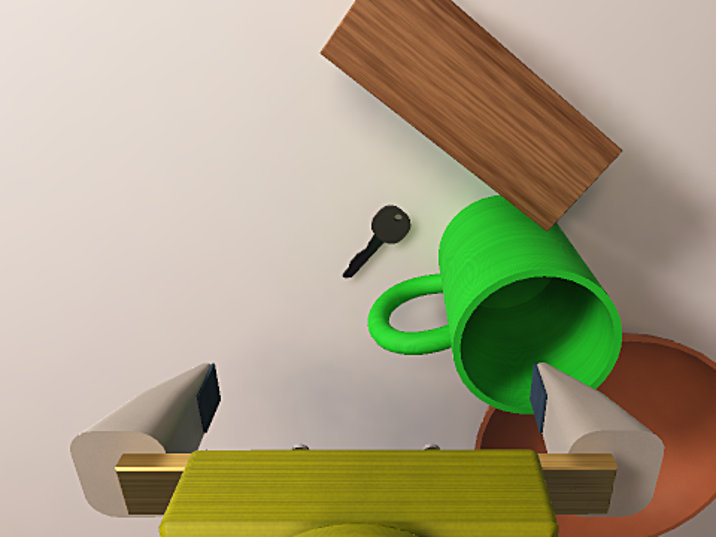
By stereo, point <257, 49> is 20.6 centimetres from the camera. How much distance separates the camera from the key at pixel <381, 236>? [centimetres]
22.9
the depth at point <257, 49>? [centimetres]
20.6
